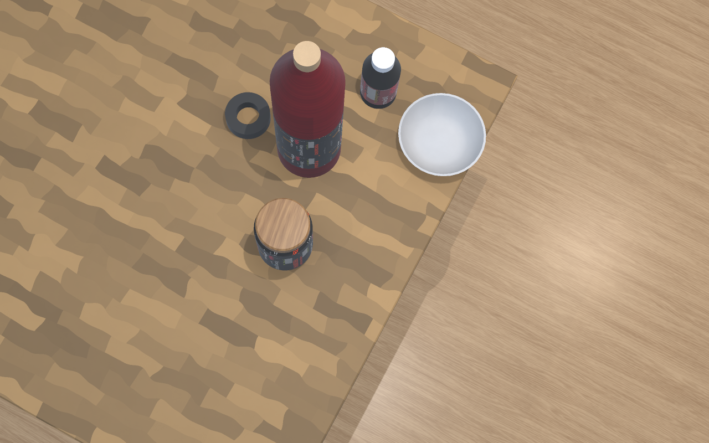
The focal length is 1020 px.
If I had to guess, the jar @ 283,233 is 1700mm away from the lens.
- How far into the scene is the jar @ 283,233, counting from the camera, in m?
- 1.27 m.
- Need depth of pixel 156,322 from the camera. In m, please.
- 1.34 m.
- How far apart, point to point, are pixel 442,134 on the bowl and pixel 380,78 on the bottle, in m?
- 0.13 m.
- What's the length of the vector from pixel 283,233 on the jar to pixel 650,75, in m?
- 1.3 m.
